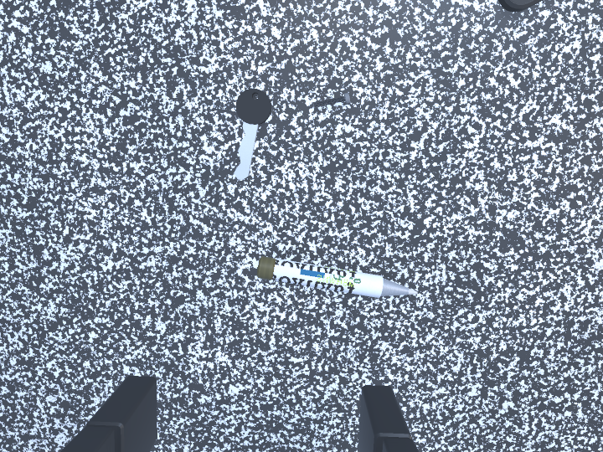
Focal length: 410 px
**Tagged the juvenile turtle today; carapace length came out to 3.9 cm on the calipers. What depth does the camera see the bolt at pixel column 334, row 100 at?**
23.5 cm

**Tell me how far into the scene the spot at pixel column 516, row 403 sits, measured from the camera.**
26.4 cm

